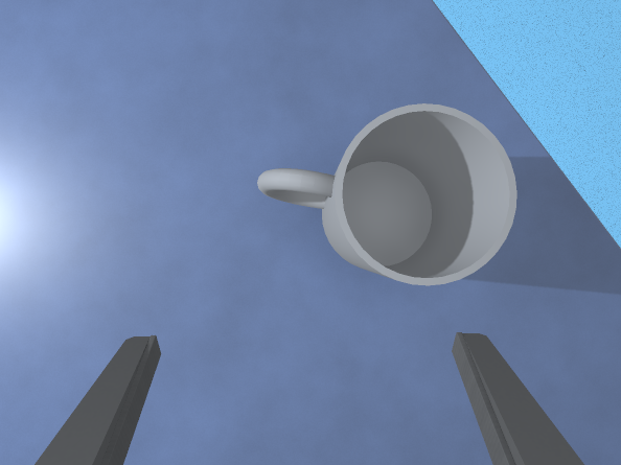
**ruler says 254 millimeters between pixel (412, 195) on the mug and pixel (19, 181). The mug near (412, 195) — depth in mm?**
283 millimetres.

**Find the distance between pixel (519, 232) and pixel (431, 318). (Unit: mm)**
80 millimetres.

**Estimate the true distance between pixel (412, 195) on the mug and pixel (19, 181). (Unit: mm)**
254 millimetres.

